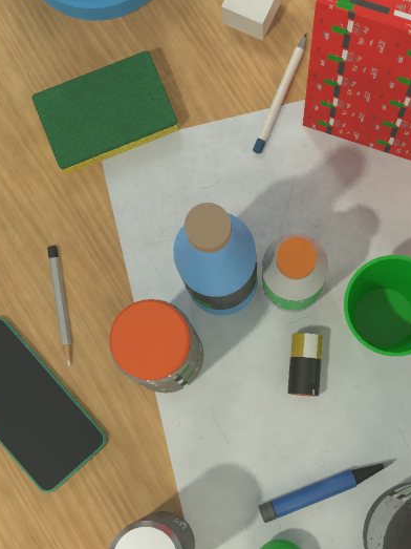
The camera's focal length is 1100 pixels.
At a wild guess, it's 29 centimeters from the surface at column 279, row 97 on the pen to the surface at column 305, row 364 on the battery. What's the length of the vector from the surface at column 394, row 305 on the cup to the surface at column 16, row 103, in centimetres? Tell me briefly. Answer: Around 37.2 cm.
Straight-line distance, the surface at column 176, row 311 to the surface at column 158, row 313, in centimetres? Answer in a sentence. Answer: They're about 1.3 cm apart.
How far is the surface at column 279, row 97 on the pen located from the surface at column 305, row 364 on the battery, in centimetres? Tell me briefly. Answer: Somewhere around 23.4 cm.
